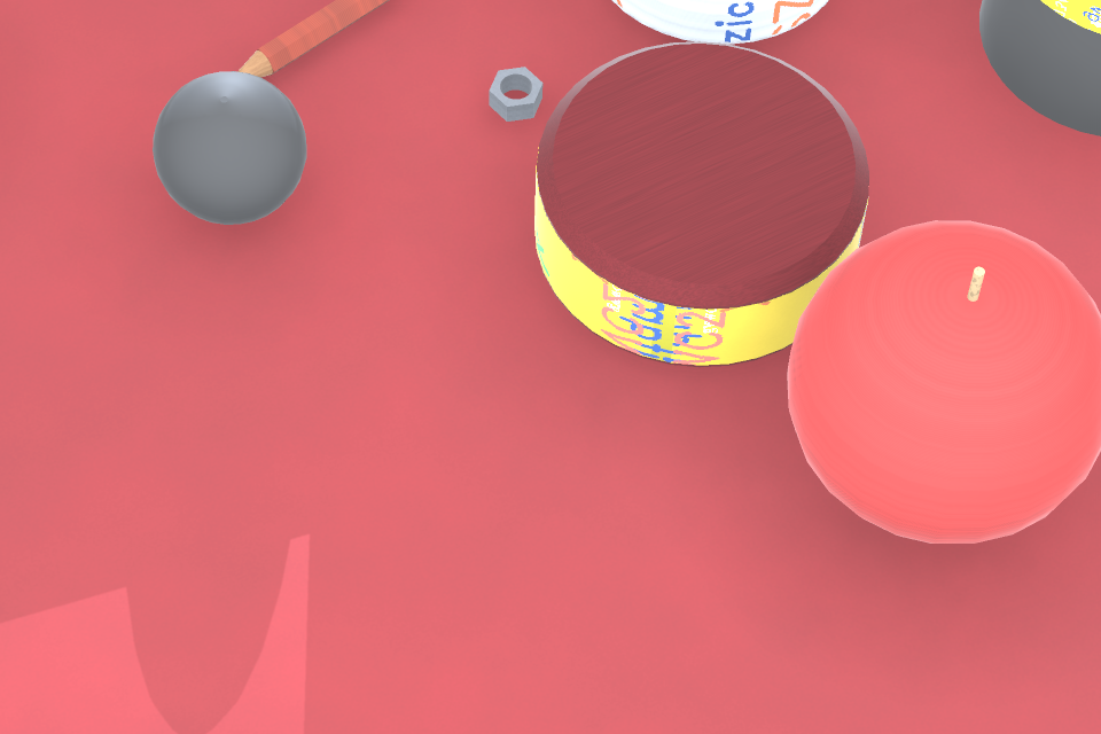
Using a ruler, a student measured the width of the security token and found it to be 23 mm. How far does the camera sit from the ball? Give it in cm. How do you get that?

Real size ~ 3.9 cm
Edges: (175, 93), (283, 201)
Size in pixels = sqrt((283 - 175)**2 + (201 - 93)**2) = 153 px
Focal length ~ 2750 px
Depth = focal length * real size / size in pixels = 2750 * 3.9 / 153 = 70.1 cm
